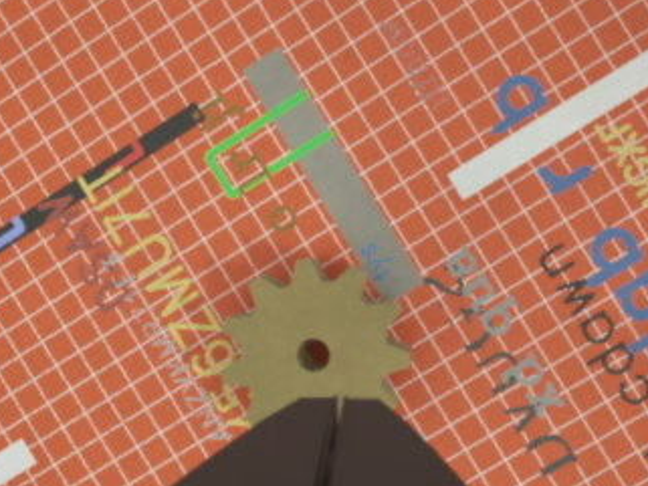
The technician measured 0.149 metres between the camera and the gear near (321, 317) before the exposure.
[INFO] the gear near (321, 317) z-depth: 0.149 metres
